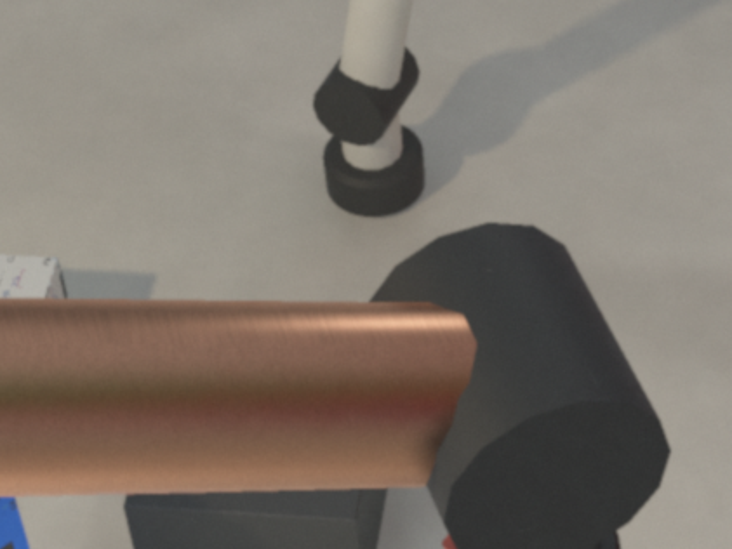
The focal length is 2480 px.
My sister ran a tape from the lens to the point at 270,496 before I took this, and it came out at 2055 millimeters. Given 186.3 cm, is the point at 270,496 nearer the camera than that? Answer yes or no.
No
